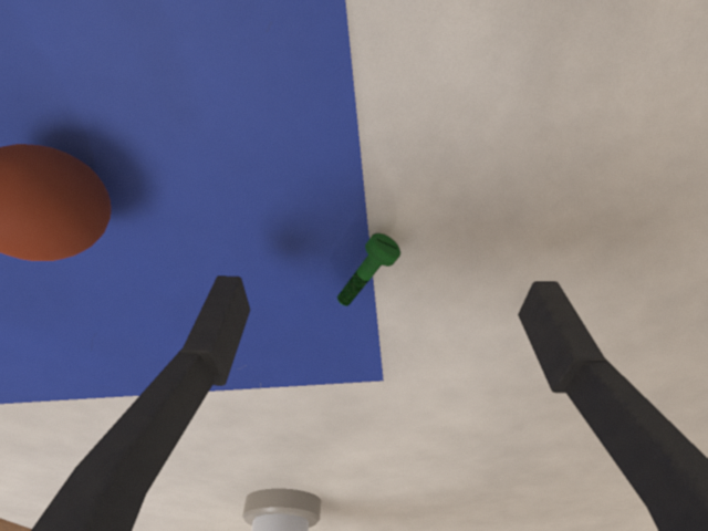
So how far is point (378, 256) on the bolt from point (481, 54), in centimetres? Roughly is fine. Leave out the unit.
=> 8
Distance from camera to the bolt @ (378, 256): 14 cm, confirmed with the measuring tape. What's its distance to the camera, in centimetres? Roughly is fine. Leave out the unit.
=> 14
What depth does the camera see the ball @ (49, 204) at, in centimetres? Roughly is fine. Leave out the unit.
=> 10
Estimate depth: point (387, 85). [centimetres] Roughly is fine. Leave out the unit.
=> 11
